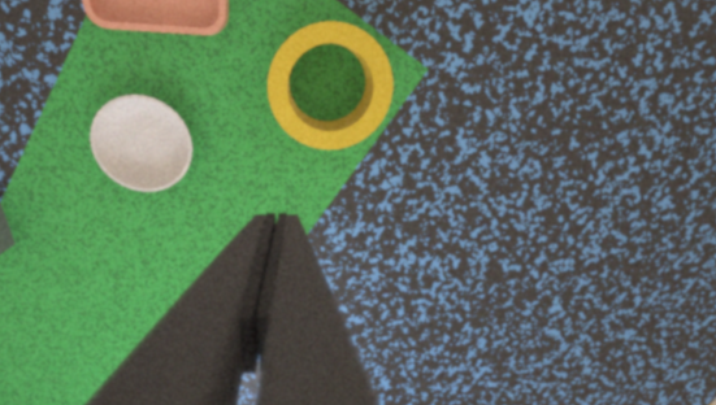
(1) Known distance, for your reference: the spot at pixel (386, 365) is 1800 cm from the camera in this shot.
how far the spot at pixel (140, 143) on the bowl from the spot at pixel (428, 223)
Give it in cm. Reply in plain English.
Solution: Roughly 31.9 cm in a straight line.
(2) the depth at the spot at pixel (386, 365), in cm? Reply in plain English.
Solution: About 53.5 cm, going by the photo. Is 1800 cm a typo?
